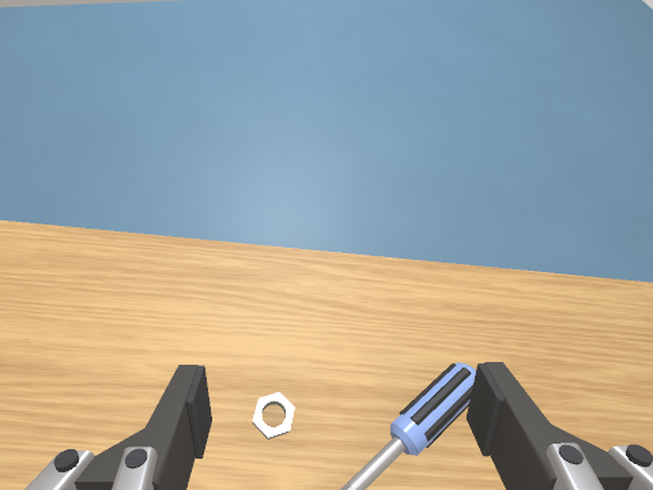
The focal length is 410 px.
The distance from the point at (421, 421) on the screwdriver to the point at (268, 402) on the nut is 77 mm.
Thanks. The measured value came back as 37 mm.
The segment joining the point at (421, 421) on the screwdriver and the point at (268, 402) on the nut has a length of 37 mm.
